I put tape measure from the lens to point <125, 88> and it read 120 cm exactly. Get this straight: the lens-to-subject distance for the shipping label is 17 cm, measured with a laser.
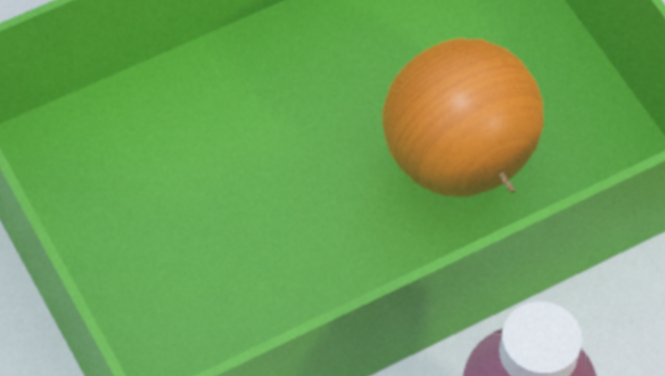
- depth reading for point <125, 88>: 120 cm
